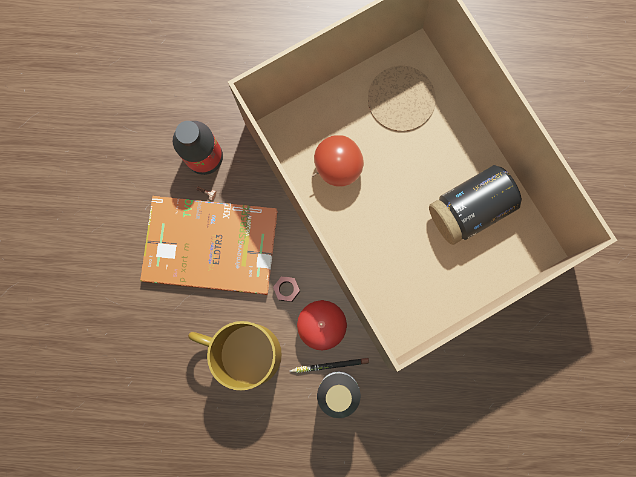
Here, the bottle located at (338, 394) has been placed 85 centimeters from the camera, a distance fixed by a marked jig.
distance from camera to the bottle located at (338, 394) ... 85 centimeters
